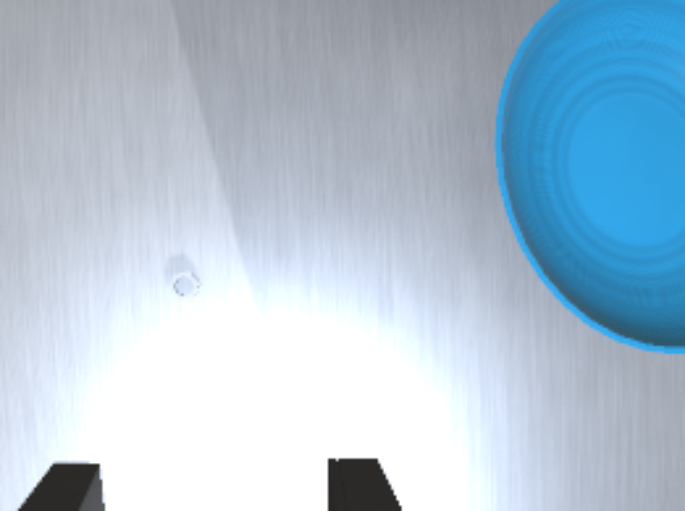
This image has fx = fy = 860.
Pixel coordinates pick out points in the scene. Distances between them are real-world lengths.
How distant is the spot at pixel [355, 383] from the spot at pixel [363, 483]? 25.9 centimetres
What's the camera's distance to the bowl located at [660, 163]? 42.4 centimetres
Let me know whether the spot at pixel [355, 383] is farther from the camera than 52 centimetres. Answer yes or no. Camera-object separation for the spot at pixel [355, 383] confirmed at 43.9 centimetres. no
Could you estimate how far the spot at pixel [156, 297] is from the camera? 42.8 centimetres
